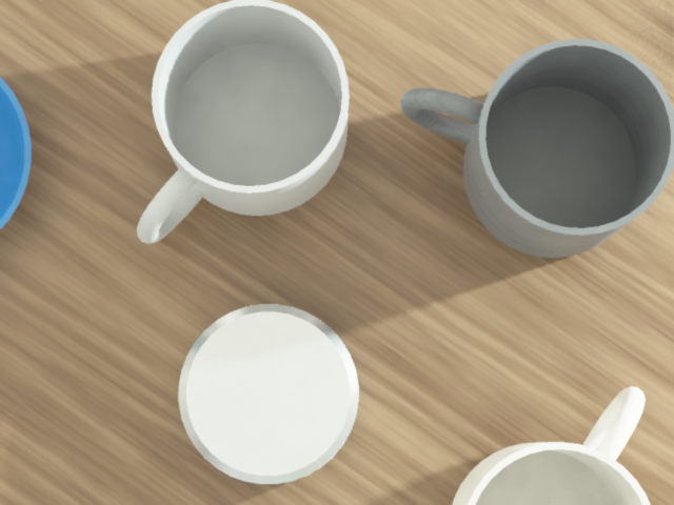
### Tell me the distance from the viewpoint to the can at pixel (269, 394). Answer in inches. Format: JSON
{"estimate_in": 33.3}

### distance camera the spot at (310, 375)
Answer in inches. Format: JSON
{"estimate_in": 33.3}

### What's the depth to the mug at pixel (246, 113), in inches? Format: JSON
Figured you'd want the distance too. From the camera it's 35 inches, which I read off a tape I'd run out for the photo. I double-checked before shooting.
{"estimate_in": 35}

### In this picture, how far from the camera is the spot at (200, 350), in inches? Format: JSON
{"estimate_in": 33.3}

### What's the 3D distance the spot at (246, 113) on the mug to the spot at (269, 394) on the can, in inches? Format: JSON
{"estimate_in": 5.6}

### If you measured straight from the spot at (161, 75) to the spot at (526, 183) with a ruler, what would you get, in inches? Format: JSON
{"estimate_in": 7.6}

